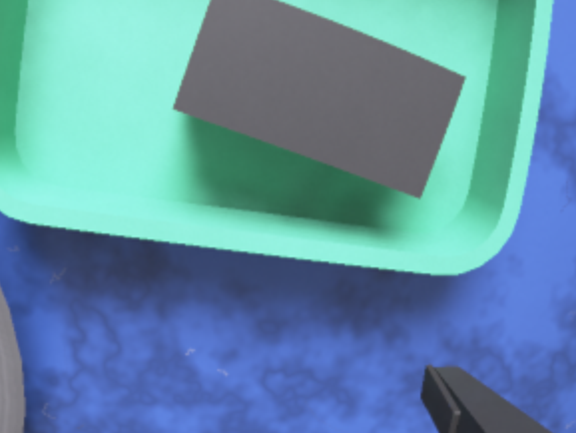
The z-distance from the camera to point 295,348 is 20.1 cm.
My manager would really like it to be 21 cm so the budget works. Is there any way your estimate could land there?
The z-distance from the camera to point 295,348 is 20.1 cm.
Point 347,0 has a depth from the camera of 17.4 cm.
